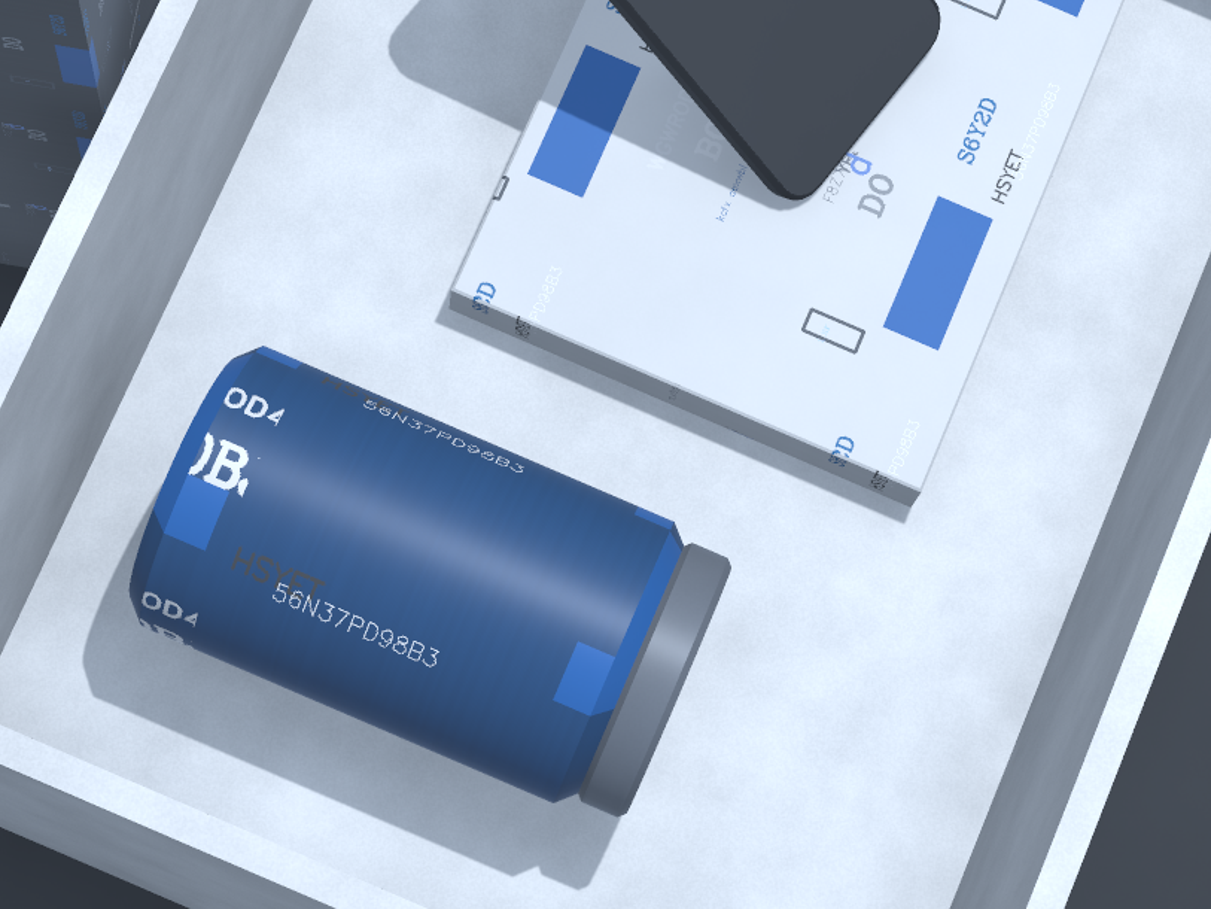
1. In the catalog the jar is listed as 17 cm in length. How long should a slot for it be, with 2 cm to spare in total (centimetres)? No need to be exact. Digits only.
19
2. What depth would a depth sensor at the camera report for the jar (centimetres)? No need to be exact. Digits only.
113
